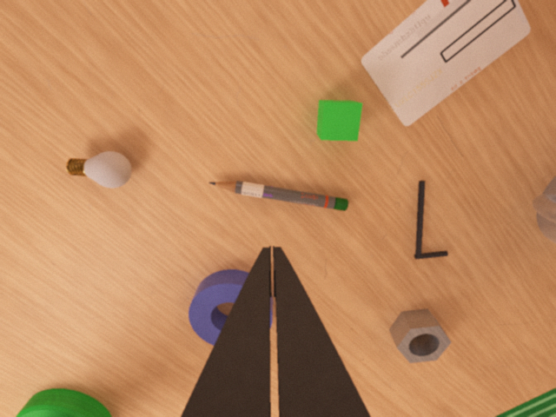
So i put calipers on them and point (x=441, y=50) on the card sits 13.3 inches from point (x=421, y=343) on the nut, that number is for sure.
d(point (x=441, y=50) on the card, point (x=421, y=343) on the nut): 13.3 inches
